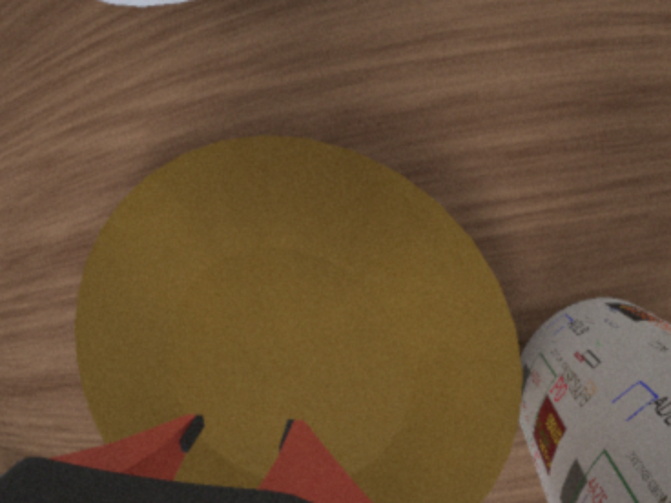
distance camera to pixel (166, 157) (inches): 7.2
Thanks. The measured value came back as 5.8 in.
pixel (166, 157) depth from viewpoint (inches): 5.8
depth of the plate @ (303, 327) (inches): 5.5
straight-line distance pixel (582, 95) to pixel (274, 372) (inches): 5.1
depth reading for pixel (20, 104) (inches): 6.4
